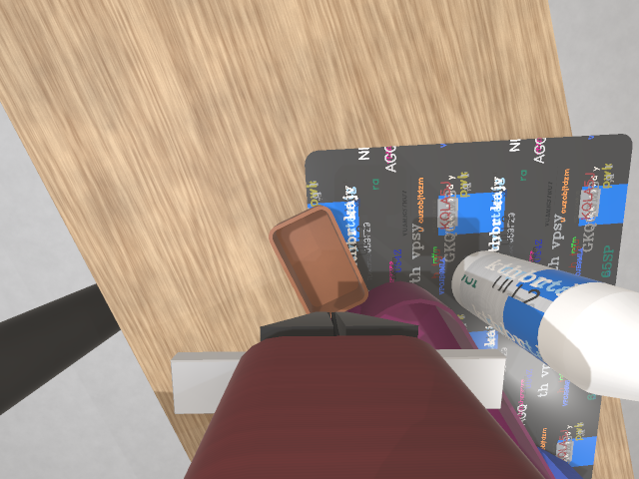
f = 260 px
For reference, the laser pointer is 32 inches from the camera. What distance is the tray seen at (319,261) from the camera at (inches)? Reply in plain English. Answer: Around 10.4 inches.
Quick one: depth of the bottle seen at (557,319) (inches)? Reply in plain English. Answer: Roughly 6.4 inches.
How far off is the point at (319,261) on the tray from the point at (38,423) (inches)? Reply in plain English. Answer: Looks like 72.4 inches.
